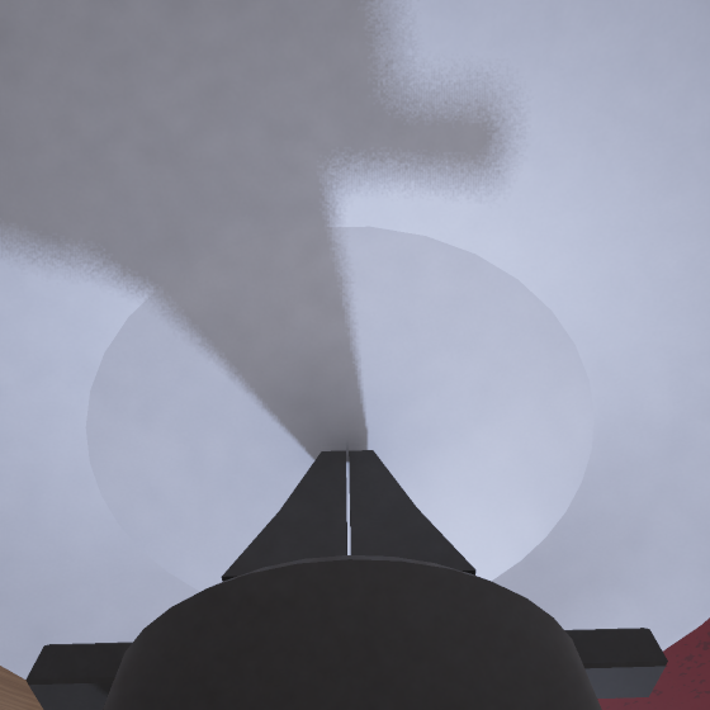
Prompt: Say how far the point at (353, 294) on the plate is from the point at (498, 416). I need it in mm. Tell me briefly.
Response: 48 millimeters

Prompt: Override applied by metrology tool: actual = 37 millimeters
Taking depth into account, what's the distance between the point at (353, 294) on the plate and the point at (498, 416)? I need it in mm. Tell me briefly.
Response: 37 millimeters

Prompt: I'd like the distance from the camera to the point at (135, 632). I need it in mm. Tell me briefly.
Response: That's 109 millimeters.

